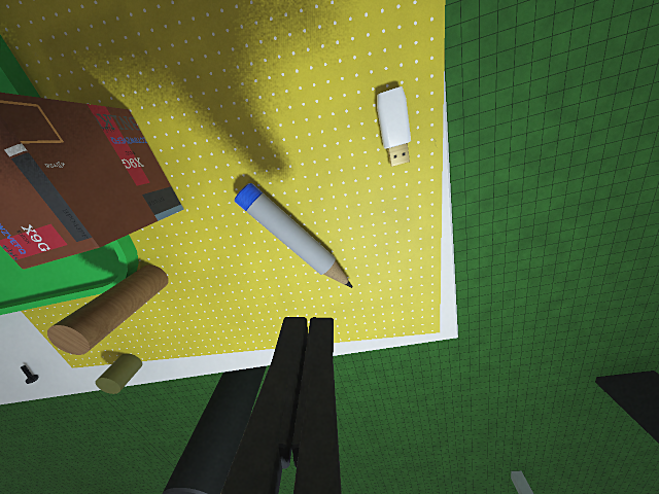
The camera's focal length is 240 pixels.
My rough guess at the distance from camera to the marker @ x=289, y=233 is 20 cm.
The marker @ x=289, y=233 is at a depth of 17 cm.
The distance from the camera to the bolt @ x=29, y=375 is 27 cm.
